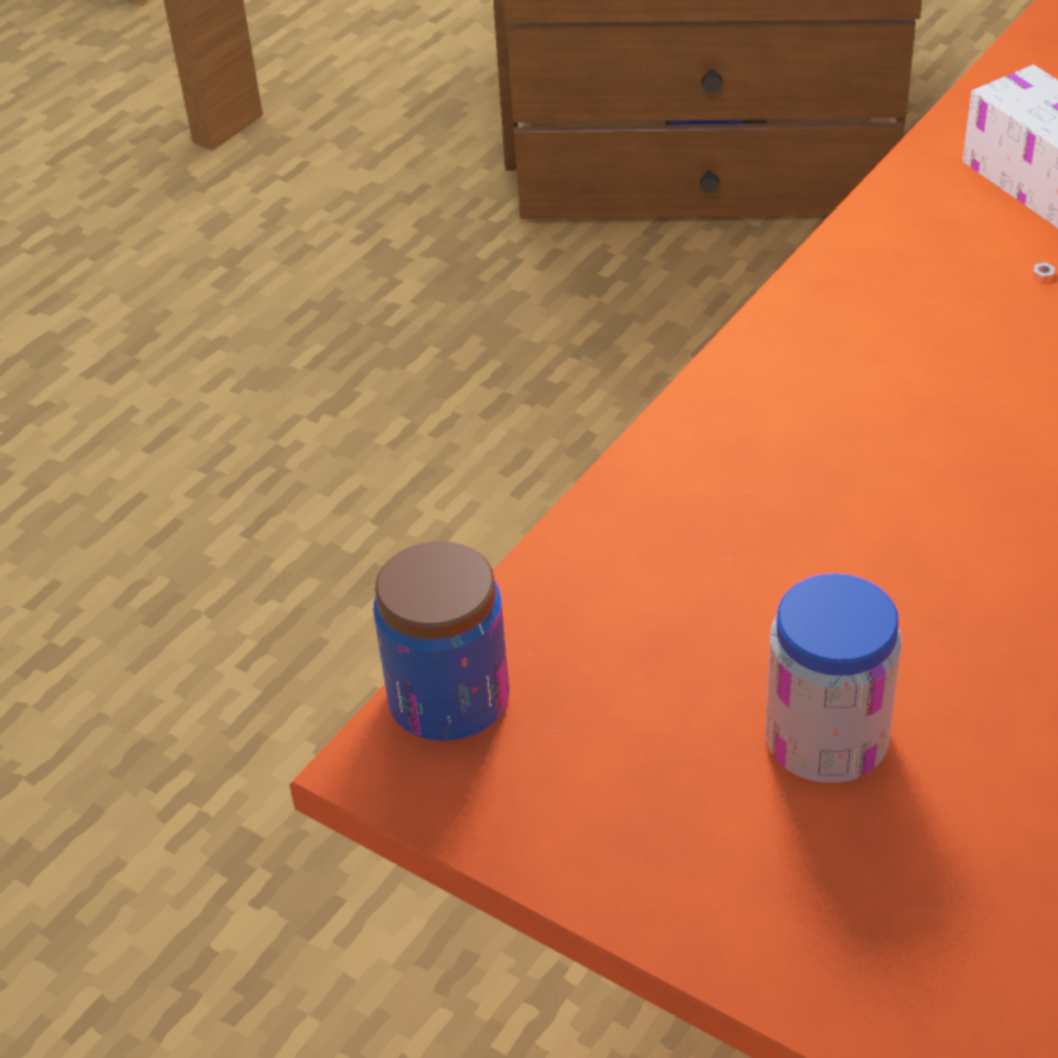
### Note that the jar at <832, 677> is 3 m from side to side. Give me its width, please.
About 3 inches, going by the photo. Is 3 m a typo?

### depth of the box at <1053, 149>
I'd estimate 62.8 inches.

